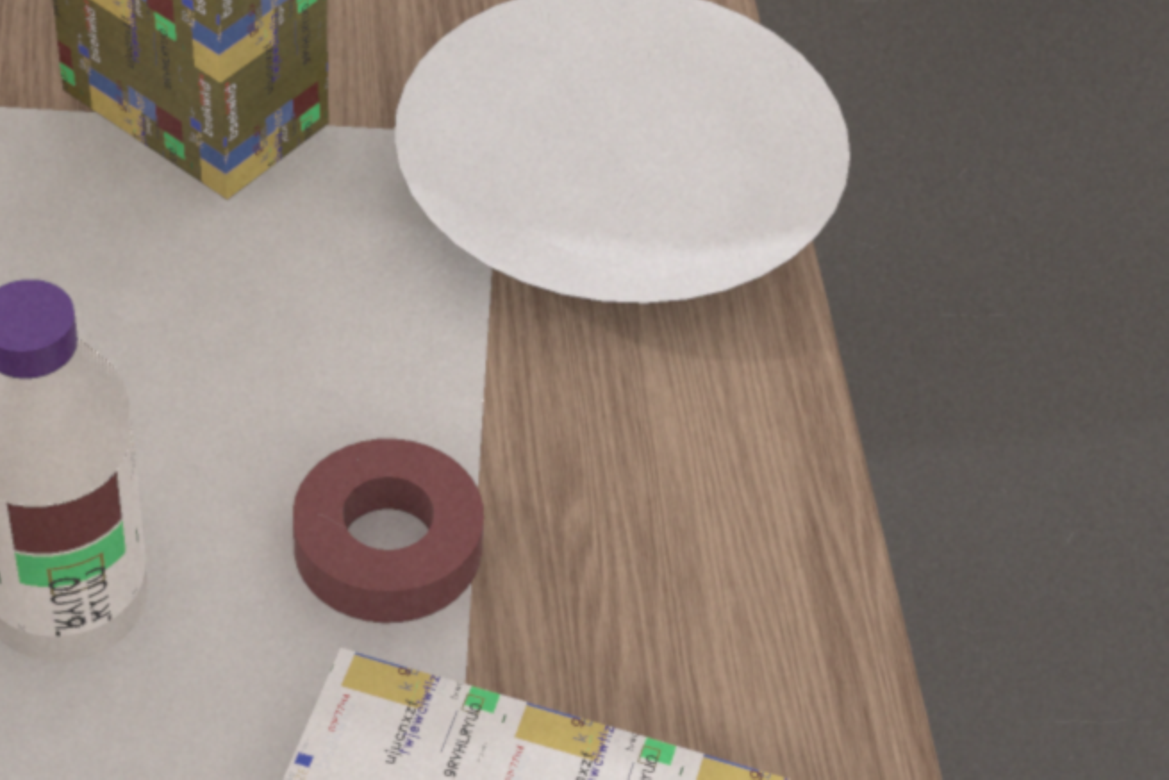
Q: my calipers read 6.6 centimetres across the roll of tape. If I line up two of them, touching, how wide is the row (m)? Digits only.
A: 0.132
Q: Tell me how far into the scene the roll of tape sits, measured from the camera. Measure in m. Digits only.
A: 0.891
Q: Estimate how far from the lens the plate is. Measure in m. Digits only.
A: 1.061
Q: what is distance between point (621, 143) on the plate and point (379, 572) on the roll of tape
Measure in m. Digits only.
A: 0.248
